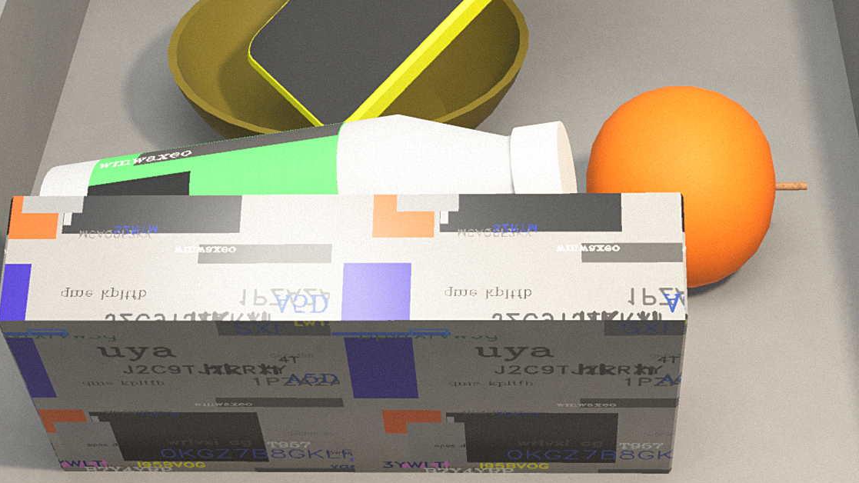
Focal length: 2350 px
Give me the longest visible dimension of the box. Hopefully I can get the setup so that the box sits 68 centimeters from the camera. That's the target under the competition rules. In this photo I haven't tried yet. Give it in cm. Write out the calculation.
Distance from the camera ~ 61.1 cm
Edge pixels: (2, 333), (685, 333)
Span in pixels = 685 - 2 = 683 px
Physical span = distance from the camera * span in pixels / focal length = 61.1 * 683 / 2350 = 17.8 cm
